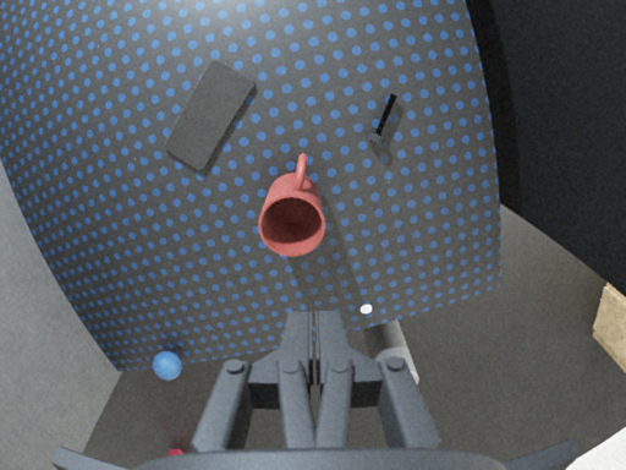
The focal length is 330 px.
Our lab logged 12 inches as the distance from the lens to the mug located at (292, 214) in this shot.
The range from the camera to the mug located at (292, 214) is 12 inches.
